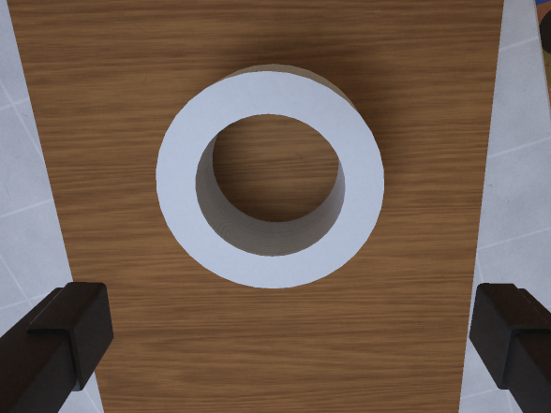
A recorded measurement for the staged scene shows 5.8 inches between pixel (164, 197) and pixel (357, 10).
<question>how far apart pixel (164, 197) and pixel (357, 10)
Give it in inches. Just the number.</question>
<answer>5.8</answer>
